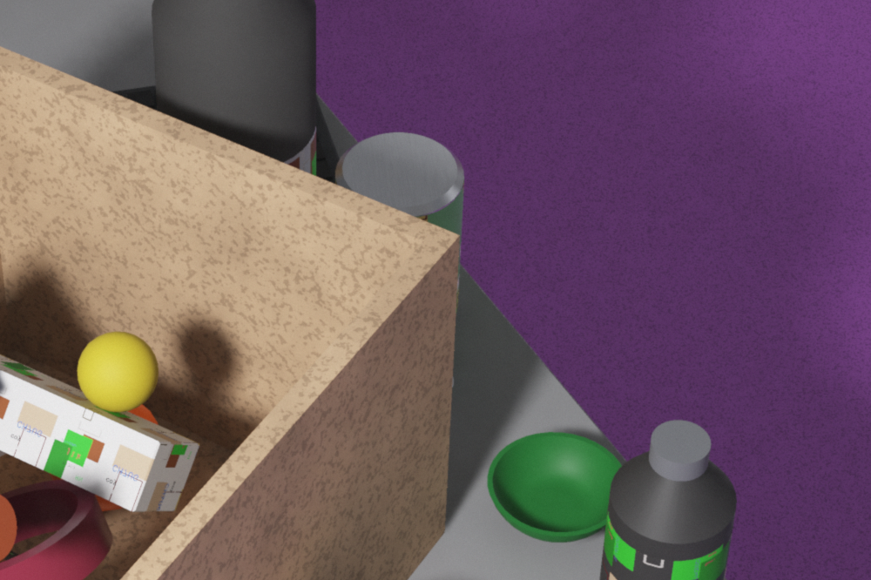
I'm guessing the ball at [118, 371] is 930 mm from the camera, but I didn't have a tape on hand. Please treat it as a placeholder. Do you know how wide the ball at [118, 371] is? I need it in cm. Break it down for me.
Distance ≈ 123.9 cm
Edge pixels: (77, 371), (158, 371)
Size in pixels = 158 - 77 = 81 px
Focal length ≈ 2540 px
True size = distance × size in pixels / focal length = 123.9 × 81 / 2540 = 4.0 cm
